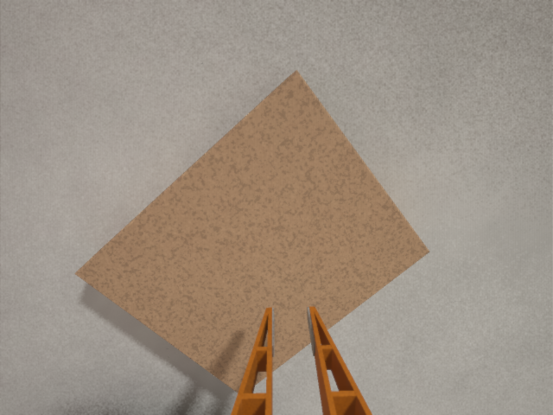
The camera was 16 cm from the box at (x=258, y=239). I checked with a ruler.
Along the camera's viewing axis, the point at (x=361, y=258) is 17.2 cm out.
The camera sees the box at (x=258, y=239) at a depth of 16 cm.
